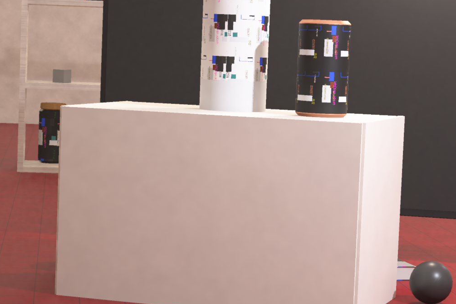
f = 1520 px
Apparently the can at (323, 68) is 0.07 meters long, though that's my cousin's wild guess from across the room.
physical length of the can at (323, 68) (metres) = 0.12
